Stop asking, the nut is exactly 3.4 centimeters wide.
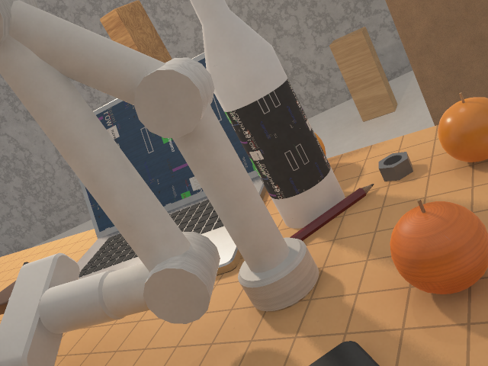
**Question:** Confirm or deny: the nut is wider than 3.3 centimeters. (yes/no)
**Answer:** yes

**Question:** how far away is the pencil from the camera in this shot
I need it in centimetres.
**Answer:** 53.8

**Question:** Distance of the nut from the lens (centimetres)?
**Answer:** 54.1

